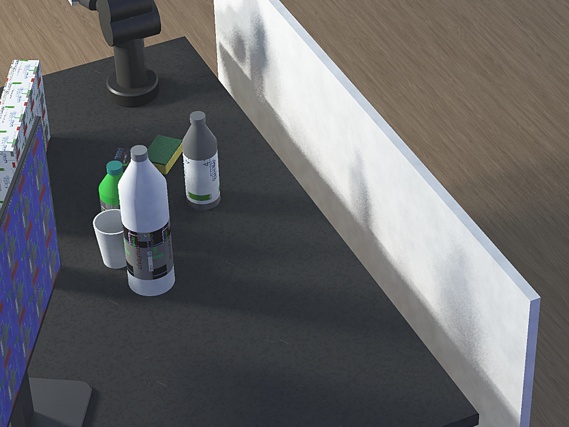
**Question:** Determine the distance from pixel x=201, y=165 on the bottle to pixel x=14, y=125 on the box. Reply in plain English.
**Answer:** About 0.37 m, straight-line.

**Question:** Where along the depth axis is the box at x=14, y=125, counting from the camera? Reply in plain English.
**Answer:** Depth: 3.42 m.

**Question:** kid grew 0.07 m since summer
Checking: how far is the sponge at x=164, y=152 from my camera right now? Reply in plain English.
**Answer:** Looks like 3.61 m.

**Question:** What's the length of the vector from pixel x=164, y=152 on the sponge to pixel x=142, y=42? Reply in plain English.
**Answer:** Just about 0.27 m.

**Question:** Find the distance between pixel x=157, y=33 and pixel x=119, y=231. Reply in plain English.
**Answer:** Around 0.61 m.

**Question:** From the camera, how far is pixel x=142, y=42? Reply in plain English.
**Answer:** It's roughly 3.73 m from the lens.

